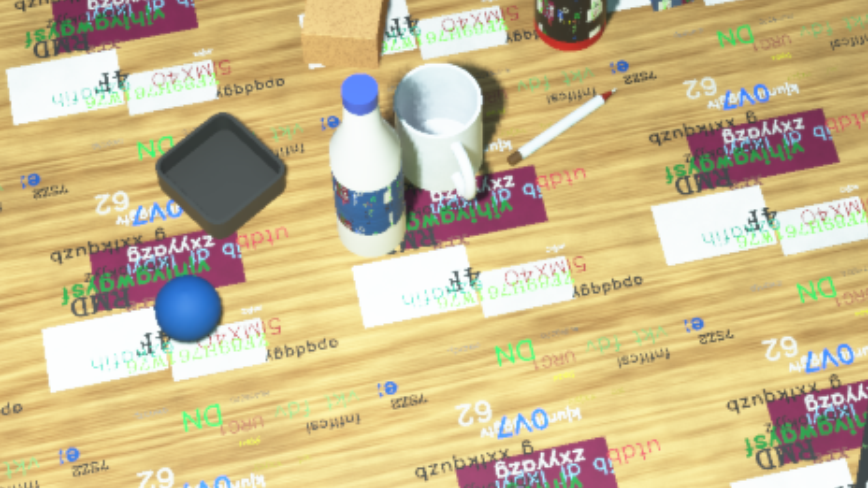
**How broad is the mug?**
The mug measures 0.07 metres across.

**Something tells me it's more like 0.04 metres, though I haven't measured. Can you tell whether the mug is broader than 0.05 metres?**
yep

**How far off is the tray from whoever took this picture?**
The distance between the lens and the tray is 2.44 metres.

